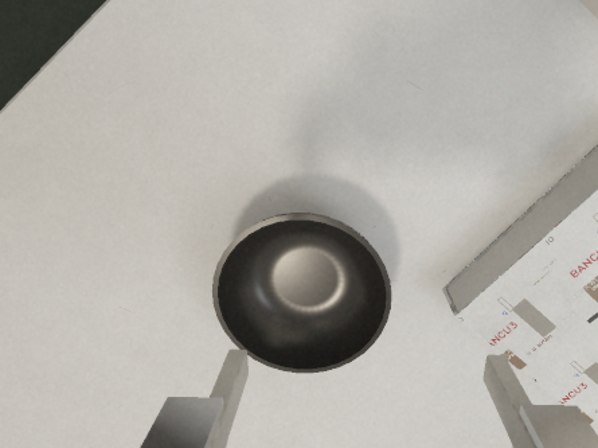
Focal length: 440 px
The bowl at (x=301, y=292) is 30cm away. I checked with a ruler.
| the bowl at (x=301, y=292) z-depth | 30cm |
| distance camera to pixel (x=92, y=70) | 27cm |
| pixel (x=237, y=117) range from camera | 27cm |
